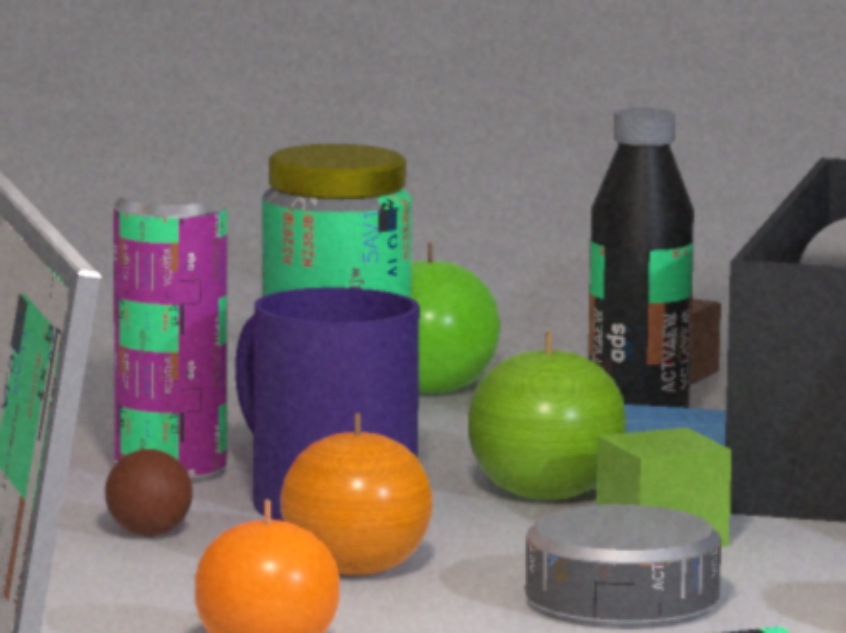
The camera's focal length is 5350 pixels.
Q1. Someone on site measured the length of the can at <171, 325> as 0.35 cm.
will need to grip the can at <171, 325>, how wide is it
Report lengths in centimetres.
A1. 5 cm

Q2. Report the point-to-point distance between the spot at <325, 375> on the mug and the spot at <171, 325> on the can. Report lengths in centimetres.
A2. 10 cm

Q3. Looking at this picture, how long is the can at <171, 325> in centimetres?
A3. That 0.35 cm doesn't fit this picture. I'd estimate 12 cm.

